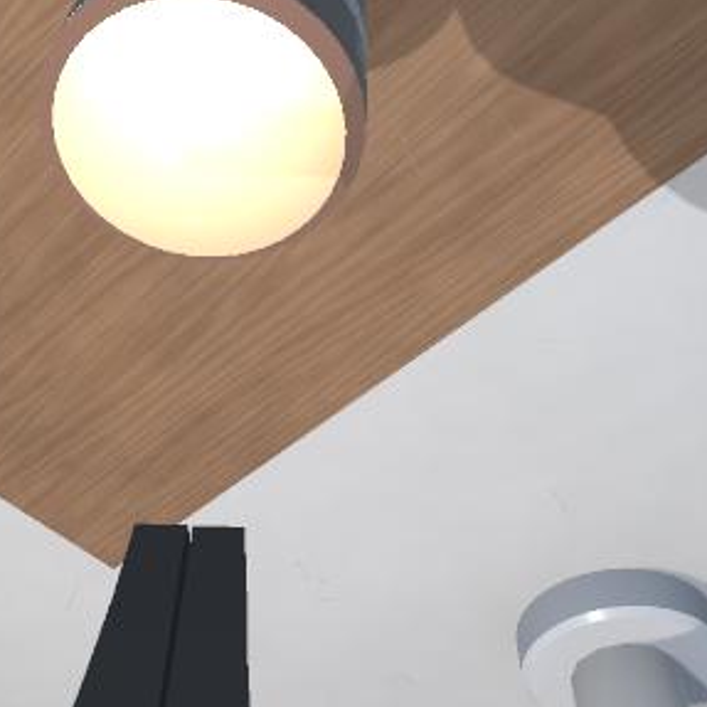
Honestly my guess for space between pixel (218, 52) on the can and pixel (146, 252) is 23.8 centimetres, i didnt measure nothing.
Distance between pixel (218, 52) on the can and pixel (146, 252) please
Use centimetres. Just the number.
18.5

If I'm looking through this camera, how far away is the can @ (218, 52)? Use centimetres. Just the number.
19.3

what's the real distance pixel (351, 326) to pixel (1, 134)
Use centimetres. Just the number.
14.1

